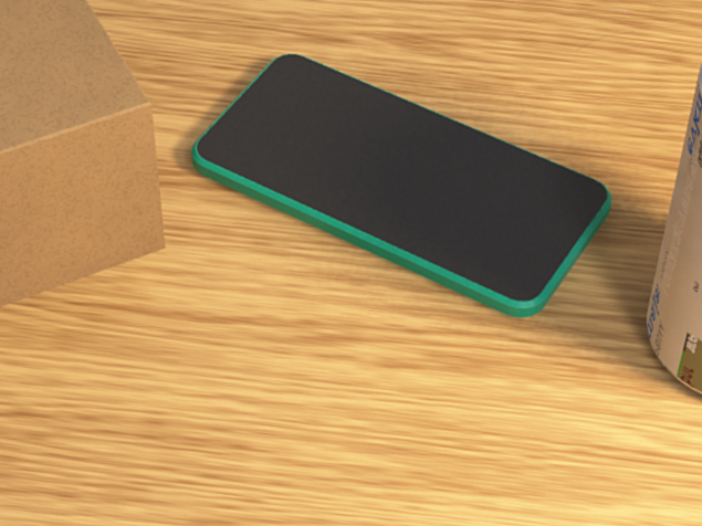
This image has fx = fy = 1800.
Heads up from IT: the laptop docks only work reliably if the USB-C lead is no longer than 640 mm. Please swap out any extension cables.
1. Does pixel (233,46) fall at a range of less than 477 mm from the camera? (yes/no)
No.
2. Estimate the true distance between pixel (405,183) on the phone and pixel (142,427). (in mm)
138
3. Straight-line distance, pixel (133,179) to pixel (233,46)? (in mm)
123
